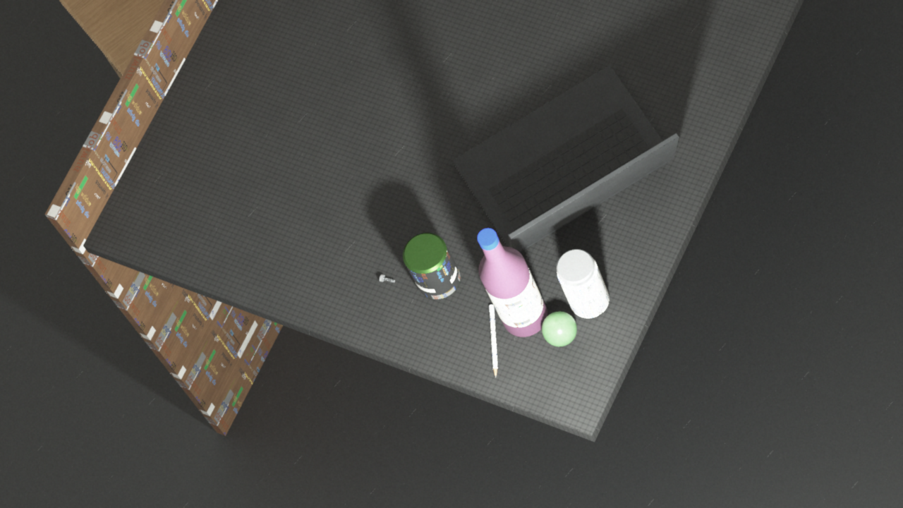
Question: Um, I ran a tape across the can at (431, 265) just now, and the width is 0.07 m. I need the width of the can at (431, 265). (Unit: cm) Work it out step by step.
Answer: Physical span = 7.0 cm (your figure)
No estimate is needed, so the answer is 7.0 cm.
